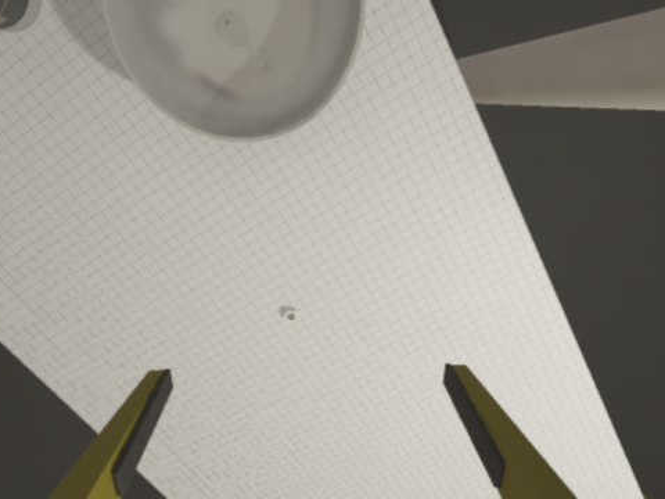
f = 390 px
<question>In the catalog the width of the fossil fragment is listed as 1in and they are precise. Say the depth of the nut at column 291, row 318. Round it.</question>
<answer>16in</answer>
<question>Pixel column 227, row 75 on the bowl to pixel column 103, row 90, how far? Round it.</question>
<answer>4in</answer>
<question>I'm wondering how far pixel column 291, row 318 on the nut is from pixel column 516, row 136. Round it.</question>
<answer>37in</answer>
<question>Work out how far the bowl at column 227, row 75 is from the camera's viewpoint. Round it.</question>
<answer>12in</answer>
